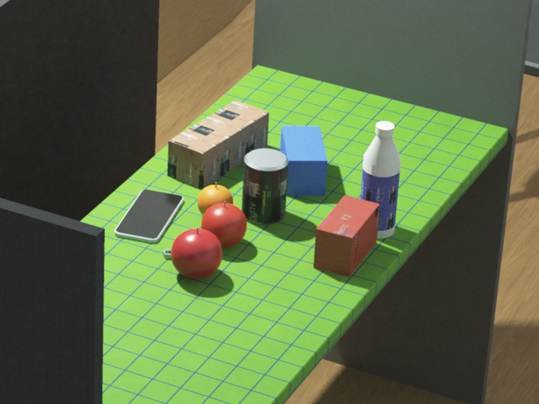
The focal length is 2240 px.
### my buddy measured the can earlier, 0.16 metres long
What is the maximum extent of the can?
0.16 metres.

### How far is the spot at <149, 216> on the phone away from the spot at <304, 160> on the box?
0.36 metres.

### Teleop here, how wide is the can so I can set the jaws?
0.09 metres.

